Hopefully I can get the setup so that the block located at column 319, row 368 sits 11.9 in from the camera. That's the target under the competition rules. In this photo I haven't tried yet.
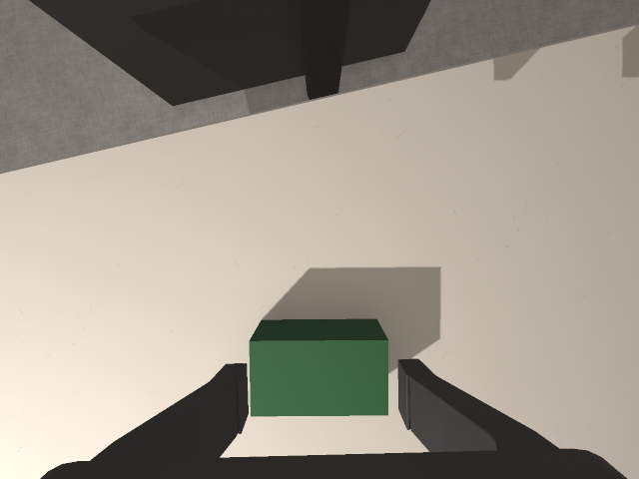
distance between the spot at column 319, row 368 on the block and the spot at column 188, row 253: 5.8 in
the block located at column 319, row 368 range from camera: 11.2 in
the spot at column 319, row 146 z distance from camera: 13.1 in
